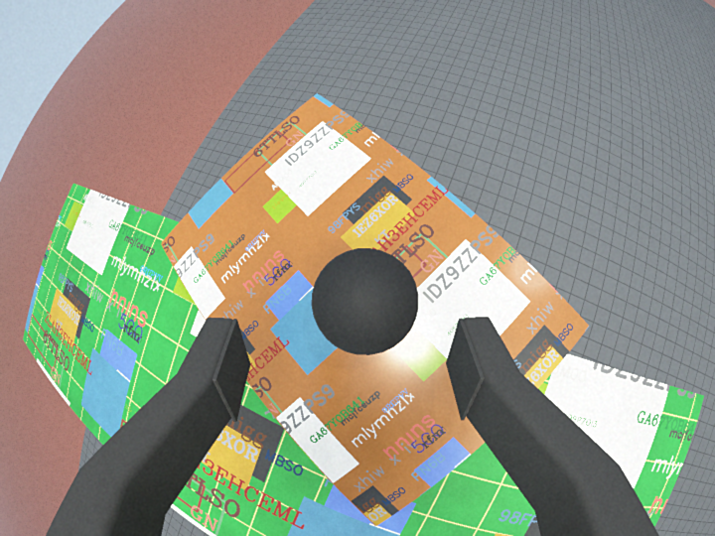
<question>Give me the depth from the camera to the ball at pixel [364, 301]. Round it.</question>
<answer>roughly 0.11 meters</answer>
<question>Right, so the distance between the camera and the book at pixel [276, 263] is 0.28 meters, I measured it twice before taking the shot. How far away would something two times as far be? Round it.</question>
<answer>0.56 meters</answer>
